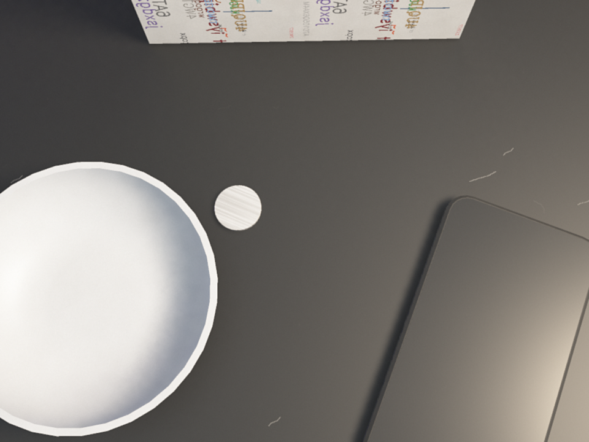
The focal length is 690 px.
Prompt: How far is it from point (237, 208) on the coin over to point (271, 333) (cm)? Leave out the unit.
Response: 6.2

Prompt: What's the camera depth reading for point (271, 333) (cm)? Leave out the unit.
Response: 31.9

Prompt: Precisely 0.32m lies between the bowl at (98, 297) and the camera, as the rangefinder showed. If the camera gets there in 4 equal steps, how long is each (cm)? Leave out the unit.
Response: 8

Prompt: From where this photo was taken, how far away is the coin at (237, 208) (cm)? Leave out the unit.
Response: 33.3

